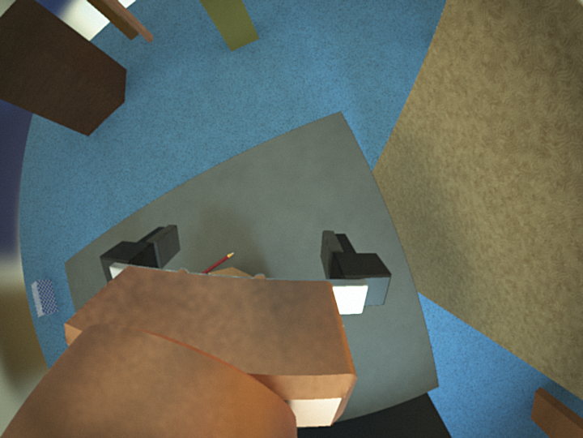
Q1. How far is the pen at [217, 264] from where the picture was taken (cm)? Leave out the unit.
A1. 44.1

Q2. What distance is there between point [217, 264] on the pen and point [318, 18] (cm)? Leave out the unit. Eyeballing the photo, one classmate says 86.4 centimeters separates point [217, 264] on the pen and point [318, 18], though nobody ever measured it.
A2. 181.5

